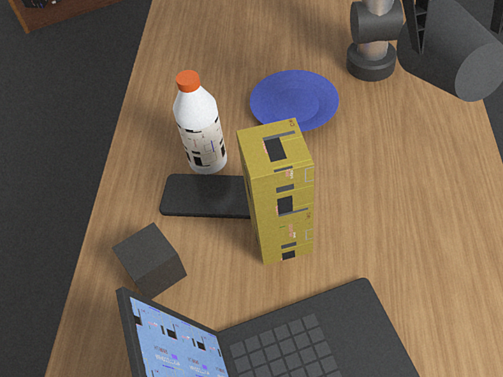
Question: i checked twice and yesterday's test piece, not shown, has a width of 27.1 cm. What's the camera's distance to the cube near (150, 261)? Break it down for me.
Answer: Actual size ≈ 6.0 cm
Endpoints: (129, 274), (172, 246)
Size in pixels = √((172 - 129)² + (274 - 246)²) = 51 px
Focal length ≈ 500 px
Depth = focal length · actual size / size in pixels = 500 · 6.0 / 51 = 58.8 cm
